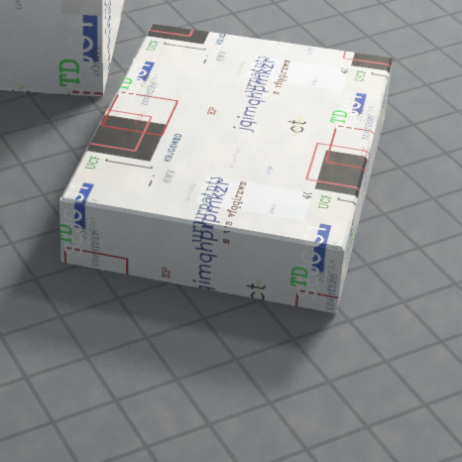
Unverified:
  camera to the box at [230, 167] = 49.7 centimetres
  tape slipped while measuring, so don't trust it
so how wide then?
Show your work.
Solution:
Distance ≈ 38.3 cm
Edges: (94, 135), (367, 186)
Span in pixels = √((367 − 94)² + (186 − 135)²) = 278 px
Focal length ≈ 1410 px
Real span = distance × span in pixels ÷ focal length = 38.3 × 278 ÷ 1410 = 7.6 cm
